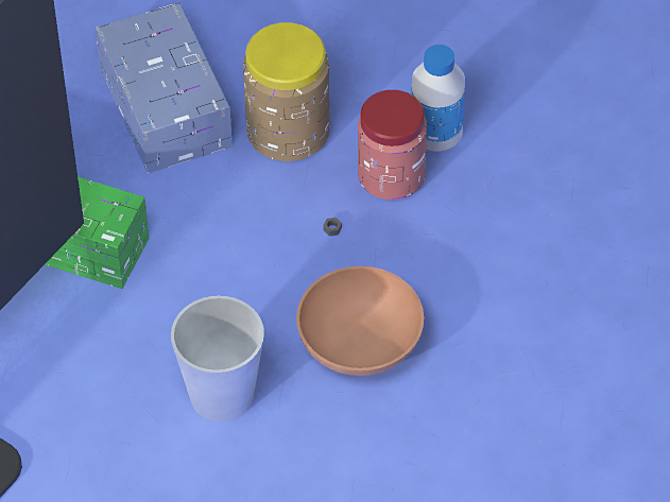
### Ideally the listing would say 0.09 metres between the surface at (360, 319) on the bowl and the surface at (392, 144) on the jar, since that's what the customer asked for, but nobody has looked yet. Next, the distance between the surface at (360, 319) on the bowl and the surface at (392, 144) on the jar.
~0.17 metres

